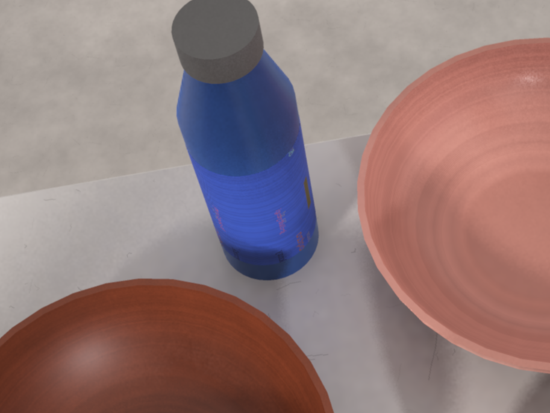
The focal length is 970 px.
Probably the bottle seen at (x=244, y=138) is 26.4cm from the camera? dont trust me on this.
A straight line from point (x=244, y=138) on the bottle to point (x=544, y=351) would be 15.2cm long.
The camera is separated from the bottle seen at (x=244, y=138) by 35.2cm.
